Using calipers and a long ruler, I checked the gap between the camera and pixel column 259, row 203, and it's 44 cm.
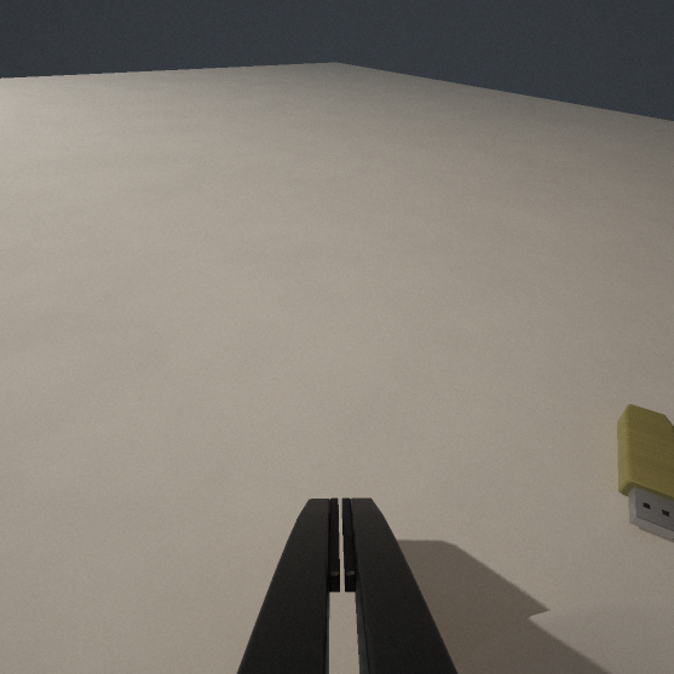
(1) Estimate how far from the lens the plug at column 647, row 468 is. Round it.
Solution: 18 cm
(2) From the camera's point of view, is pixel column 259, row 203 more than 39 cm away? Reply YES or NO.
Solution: YES
